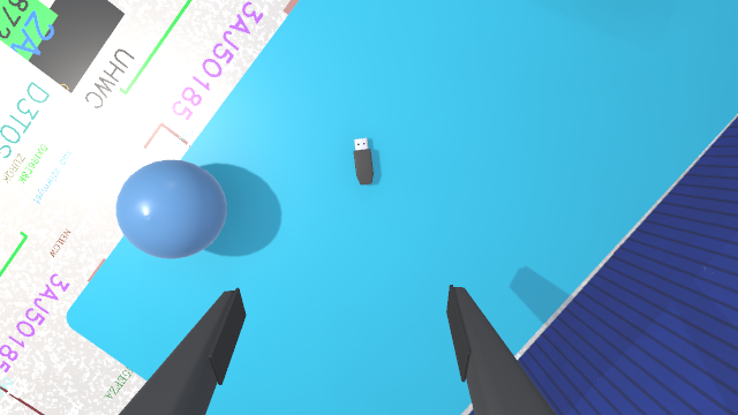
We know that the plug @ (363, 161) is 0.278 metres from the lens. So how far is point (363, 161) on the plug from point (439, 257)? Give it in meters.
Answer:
0.092
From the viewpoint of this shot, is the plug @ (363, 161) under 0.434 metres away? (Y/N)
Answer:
Y
